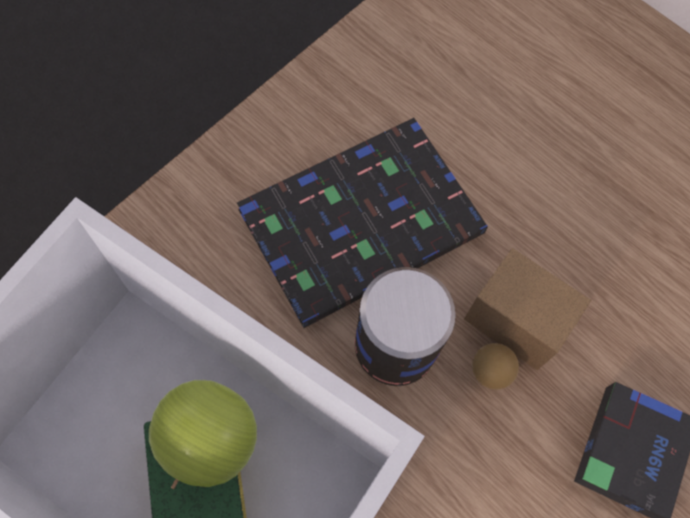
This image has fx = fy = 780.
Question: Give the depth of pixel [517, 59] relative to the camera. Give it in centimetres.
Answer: 82

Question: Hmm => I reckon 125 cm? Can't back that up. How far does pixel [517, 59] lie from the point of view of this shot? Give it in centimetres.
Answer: 82

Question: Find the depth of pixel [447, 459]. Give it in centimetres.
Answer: 68

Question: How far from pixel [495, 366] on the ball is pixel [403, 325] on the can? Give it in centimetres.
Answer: 11

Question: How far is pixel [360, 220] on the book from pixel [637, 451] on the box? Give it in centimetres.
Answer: 31

